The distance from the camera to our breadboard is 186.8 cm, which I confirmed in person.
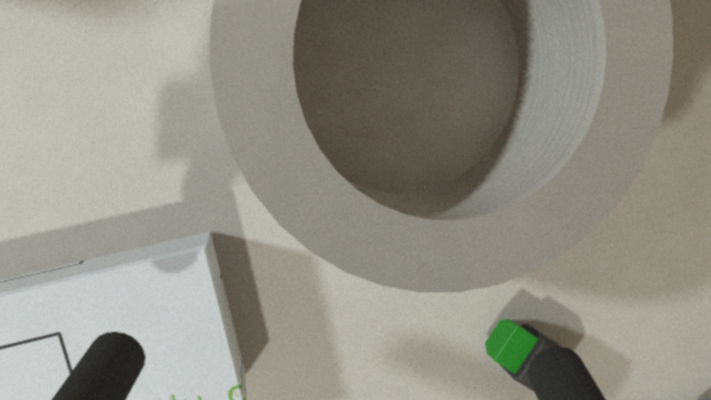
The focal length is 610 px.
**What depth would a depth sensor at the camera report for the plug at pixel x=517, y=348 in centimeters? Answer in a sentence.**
Seen from the camera, the plug at pixel x=517, y=348 lies at a depth of 19.5 cm.

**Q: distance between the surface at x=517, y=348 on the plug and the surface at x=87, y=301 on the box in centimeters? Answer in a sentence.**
Measured point to point, the surface at x=517, y=348 on the plug and the surface at x=87, y=301 on the box are 12.8 cm apart.

